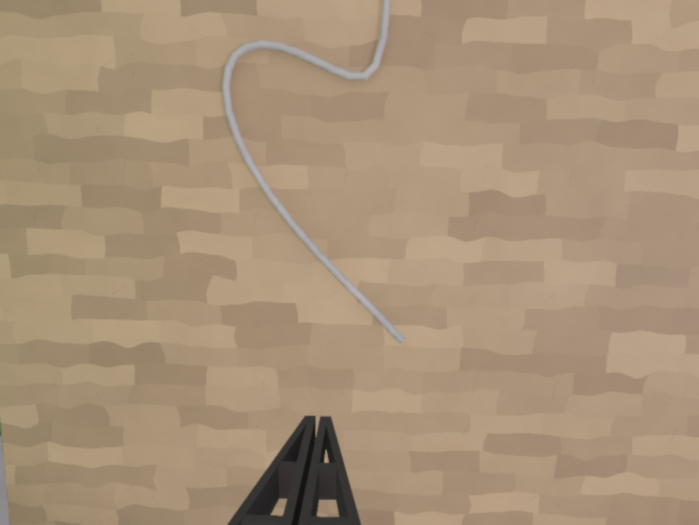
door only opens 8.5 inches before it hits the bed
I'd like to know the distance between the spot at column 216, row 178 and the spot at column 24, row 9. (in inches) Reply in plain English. It's about 6.9 inches.
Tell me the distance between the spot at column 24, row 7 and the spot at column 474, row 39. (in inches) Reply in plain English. approx 12.5 inches
